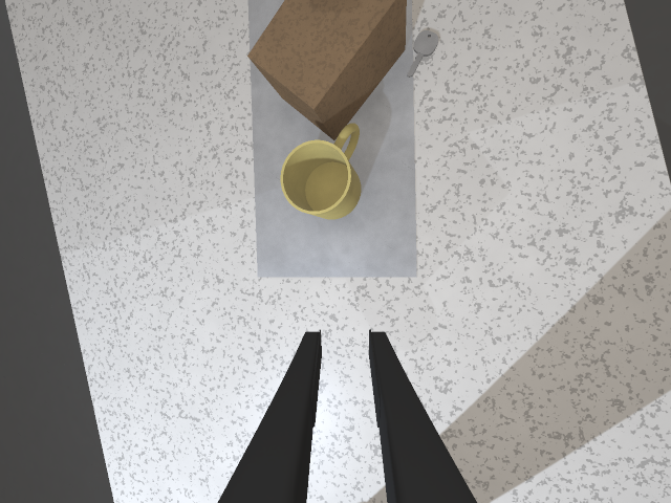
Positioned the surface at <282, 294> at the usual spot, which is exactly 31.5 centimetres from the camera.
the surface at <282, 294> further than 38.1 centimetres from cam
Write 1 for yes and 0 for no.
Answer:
0
